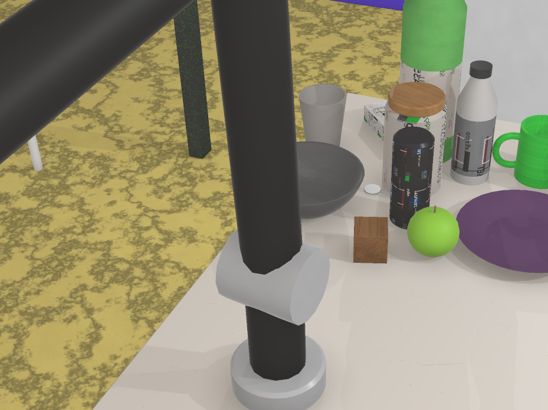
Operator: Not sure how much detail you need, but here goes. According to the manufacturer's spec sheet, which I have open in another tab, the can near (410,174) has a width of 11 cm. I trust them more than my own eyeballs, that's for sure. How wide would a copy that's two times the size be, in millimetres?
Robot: 220 mm
